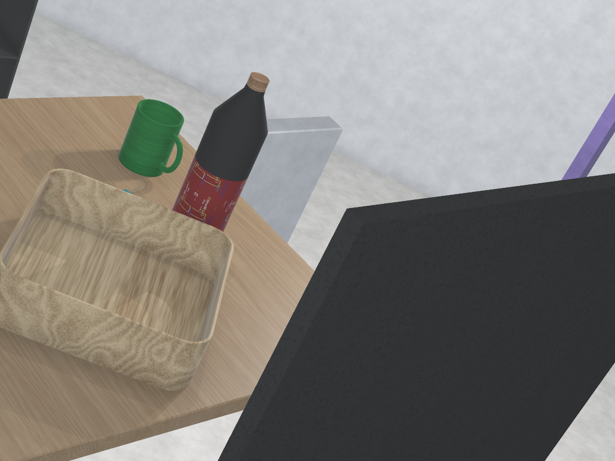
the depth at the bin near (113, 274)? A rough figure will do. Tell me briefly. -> I'd say 1.7 m.
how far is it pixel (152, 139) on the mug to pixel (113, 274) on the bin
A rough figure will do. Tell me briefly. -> Roughly 0.3 m in a straight line.
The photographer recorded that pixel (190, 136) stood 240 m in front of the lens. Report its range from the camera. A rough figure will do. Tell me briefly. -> I think there's been a mix-up: it looks like 4.2 m, not 240 m.
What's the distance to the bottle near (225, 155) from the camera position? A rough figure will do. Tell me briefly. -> Roughly 1.7 m from the viewpoint.
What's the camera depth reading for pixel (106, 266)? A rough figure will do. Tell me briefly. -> Maybe 1.7 m.
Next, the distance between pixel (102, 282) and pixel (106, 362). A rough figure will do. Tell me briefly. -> 0.2 m or so.
